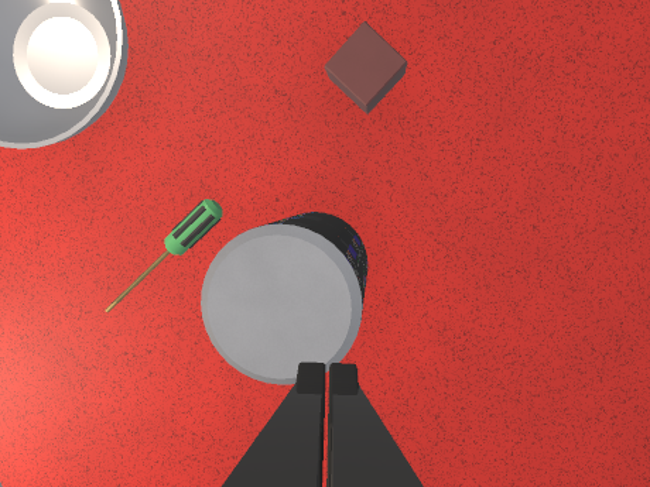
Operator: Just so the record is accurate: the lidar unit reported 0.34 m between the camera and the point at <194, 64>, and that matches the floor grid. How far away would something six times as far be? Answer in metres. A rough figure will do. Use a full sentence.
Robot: That would be 2.04 m.
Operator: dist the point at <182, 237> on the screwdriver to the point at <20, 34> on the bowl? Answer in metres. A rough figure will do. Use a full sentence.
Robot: The straight-line distance between the point at <182, 237> on the screwdriver and the point at <20, 34> on the bowl is 0.18 m.
